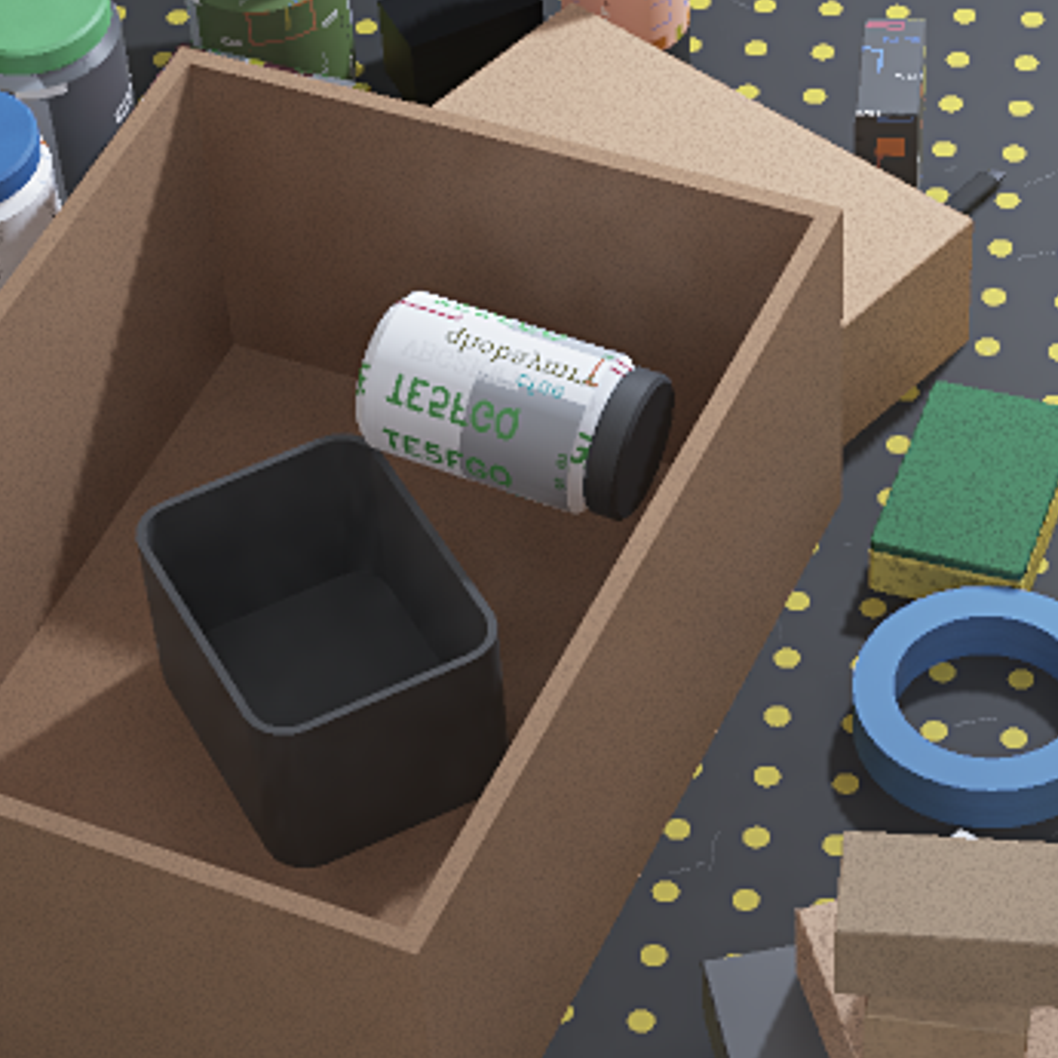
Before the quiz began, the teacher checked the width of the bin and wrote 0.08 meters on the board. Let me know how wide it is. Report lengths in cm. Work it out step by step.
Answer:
Real size ~ 8.0 cm (given)
So the width is 8.0 cm.
